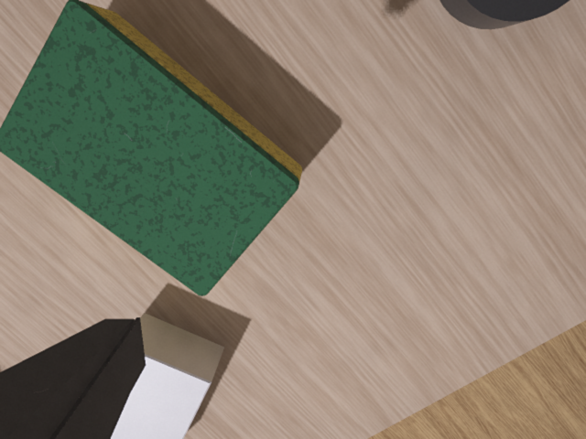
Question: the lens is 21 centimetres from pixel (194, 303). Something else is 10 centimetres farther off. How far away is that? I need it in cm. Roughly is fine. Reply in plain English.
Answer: It works out to 31 centimetres.

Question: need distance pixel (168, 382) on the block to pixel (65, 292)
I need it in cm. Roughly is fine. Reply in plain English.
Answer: It comes to 8 centimetres.

